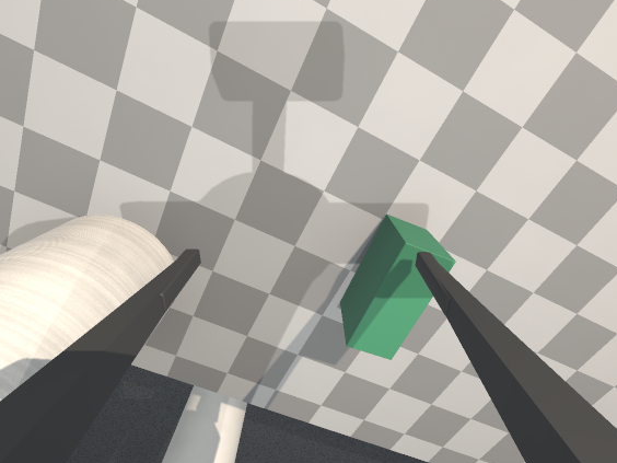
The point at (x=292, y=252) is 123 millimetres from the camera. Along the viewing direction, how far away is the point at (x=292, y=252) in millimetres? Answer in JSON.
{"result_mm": 123}
